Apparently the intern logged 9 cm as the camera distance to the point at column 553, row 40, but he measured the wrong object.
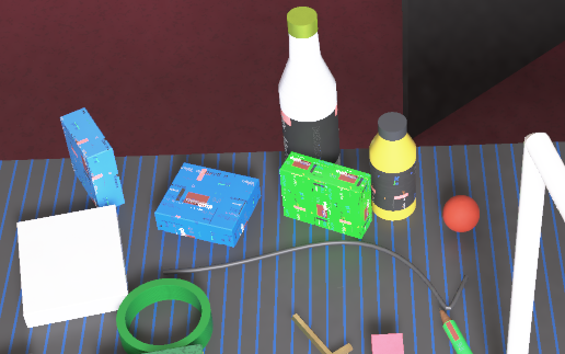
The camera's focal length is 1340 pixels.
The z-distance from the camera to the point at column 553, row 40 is 254 cm.
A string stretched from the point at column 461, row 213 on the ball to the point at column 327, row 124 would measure 17 cm.
